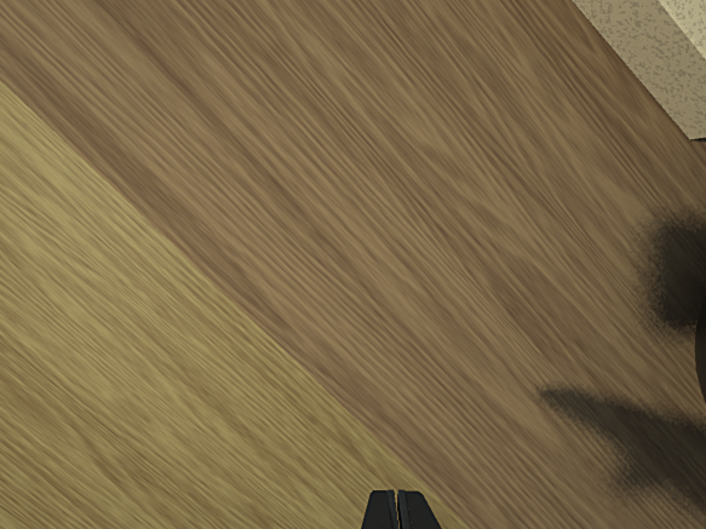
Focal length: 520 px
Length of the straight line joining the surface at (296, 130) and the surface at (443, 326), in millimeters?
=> 95 millimeters.
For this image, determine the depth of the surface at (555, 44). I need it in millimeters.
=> 201 millimeters.
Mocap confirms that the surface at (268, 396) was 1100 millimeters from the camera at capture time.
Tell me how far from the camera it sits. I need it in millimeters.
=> 1100 millimeters.
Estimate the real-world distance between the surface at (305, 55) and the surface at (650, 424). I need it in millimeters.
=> 221 millimeters.
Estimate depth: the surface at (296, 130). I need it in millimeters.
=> 197 millimeters.
